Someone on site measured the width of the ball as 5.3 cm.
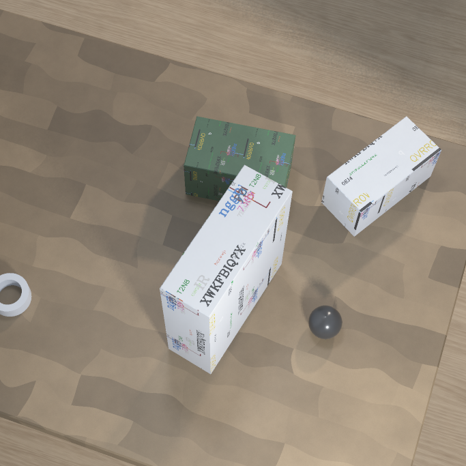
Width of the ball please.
5.3 cm
